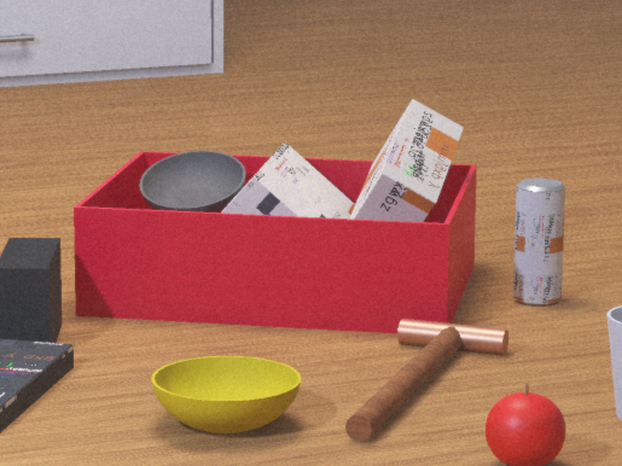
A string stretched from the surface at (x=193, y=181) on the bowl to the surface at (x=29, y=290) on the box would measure 0.4 metres.
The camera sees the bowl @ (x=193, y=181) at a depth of 2.6 metres.
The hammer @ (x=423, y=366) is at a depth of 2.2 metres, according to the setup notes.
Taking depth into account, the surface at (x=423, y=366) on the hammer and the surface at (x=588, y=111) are 1.5 metres apart.
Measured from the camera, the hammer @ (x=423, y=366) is 2.2 metres away.
